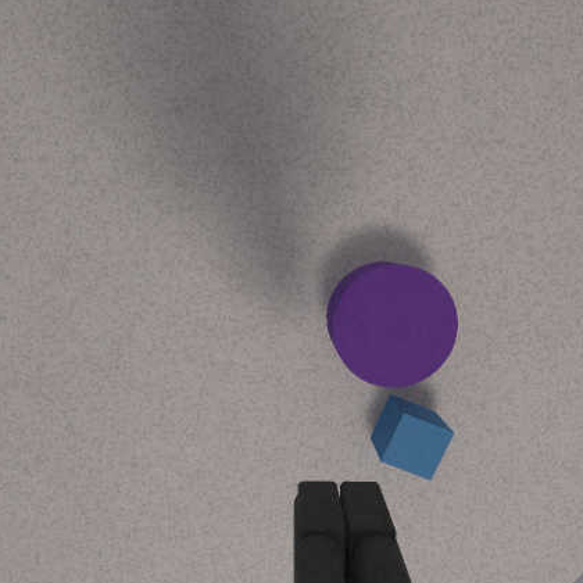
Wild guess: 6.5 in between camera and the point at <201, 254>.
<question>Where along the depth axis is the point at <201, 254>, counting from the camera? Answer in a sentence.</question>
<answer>The depth is 7.9 in.</answer>
